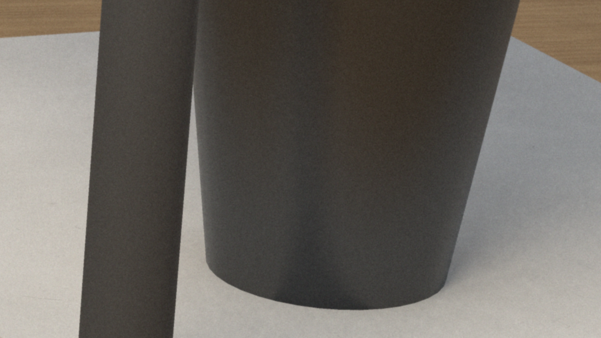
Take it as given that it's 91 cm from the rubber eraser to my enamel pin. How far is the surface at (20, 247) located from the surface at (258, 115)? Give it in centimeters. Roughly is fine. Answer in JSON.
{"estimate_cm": 7}
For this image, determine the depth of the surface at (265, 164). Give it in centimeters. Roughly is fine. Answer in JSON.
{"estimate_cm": 77}
